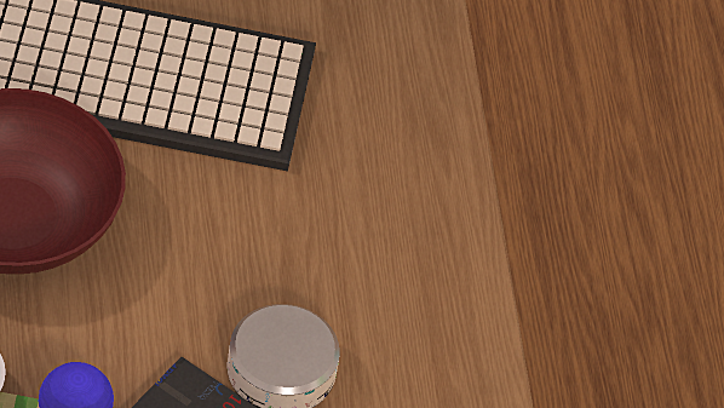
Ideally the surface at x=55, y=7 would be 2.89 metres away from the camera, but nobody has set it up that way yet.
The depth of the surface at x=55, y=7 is 3.13 metres.
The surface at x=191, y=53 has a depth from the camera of 3.11 metres.
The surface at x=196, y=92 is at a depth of 3.09 metres.
